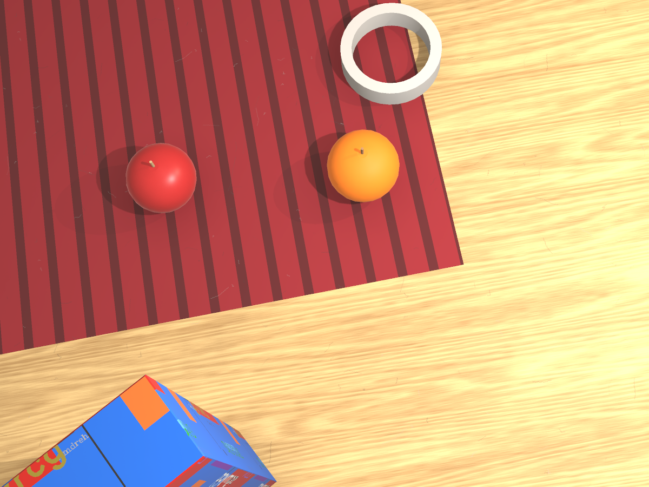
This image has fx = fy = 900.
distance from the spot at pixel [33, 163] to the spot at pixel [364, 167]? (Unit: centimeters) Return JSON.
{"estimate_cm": 33.2}
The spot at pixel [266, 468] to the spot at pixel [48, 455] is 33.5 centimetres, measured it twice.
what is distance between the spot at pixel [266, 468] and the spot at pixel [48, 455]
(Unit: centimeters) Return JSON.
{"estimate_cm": 33.5}
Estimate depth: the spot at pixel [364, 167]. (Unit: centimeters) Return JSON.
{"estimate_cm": 79.5}
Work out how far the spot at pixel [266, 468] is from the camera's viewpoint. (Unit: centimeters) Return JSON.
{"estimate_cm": 78.1}
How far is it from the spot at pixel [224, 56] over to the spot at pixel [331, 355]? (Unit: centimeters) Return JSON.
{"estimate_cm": 32.2}
